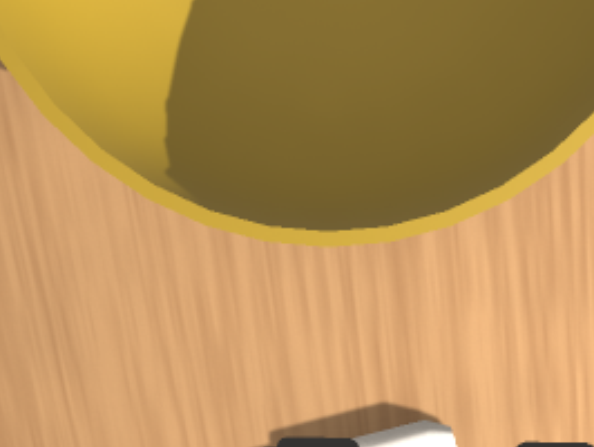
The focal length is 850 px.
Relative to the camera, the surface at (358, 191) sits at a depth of 18 cm.
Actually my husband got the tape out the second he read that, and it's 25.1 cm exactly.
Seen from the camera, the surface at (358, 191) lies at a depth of 25.1 cm.
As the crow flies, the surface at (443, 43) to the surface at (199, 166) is 8.8 cm.
